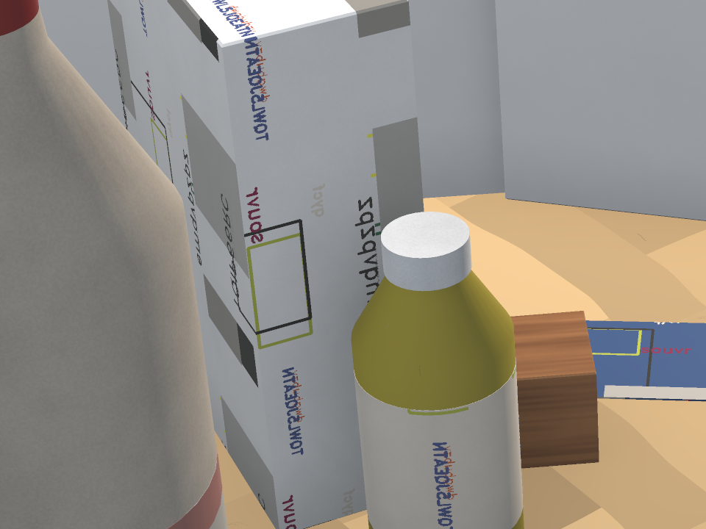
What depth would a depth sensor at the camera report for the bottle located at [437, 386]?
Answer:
0.804 m
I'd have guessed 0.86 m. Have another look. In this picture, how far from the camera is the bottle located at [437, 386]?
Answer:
0.804 m
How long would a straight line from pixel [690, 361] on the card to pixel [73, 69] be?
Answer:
0.416 m
